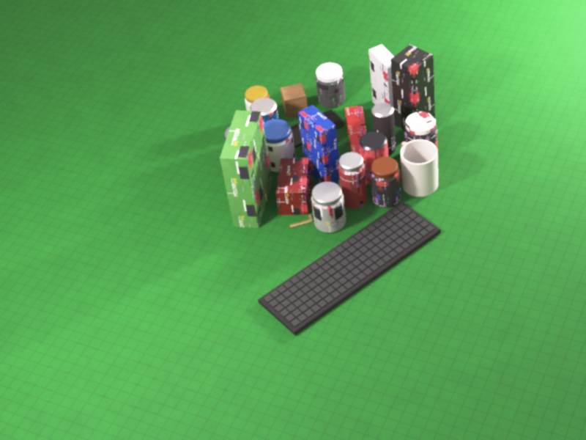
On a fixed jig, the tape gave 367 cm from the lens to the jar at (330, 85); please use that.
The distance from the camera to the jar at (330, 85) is 367 cm.
